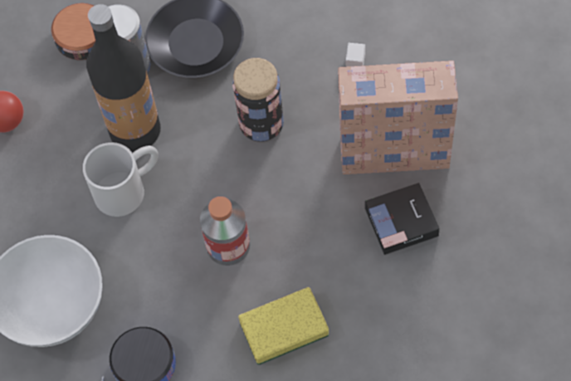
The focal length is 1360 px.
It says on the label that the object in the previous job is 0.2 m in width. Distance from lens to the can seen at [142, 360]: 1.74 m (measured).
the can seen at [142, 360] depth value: 1.74 m
